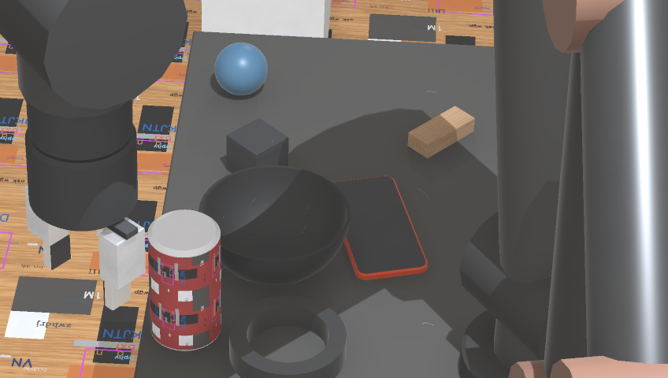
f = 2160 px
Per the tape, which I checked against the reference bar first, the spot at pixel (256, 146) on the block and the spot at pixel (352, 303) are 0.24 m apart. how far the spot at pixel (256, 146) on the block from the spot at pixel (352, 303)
0.24 m

